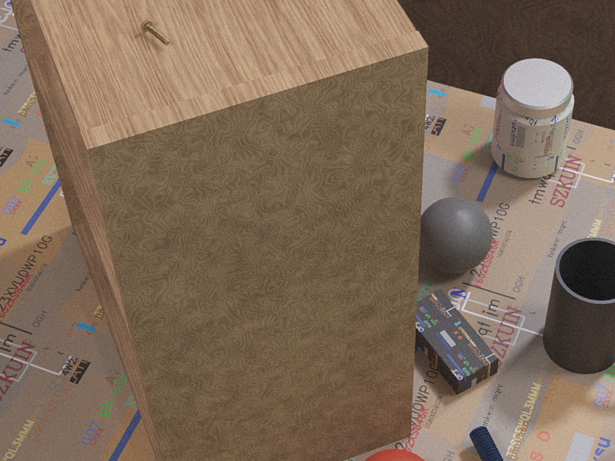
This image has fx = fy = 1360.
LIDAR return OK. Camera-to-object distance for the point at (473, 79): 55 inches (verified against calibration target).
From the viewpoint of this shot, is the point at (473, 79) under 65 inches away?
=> Yes
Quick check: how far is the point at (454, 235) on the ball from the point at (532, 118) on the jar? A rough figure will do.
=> It comes to 4 inches.
